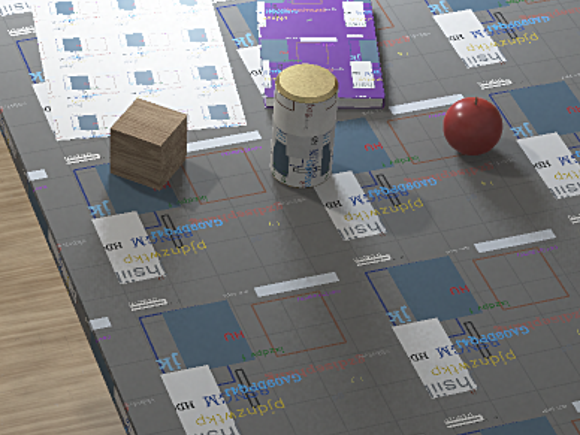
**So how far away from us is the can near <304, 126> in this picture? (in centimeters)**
Approximately 246 centimeters

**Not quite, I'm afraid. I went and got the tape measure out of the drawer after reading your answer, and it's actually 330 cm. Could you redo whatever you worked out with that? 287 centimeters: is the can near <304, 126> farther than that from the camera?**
Yes

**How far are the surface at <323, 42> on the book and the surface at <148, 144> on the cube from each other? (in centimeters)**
Approximately 42 centimeters

